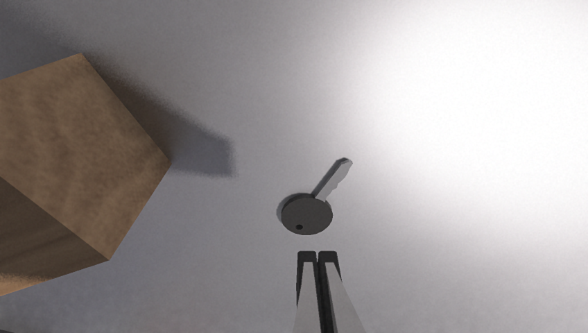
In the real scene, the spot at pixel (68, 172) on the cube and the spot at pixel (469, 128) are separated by 15 cm, point to point.
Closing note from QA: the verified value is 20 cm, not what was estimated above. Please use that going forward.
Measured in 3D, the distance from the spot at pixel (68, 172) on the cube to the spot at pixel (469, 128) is 20 cm.
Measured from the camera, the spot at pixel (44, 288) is 24 cm away.
